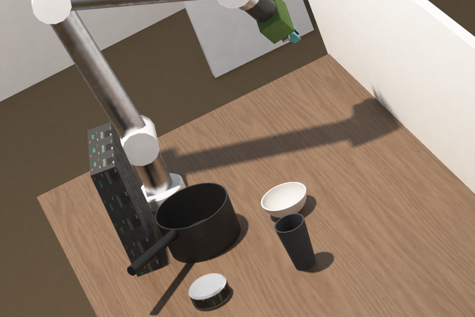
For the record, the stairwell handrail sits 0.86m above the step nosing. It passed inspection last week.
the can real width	0.08m.
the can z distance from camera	3.61m.
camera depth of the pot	3.74m.
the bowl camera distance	3.87m.
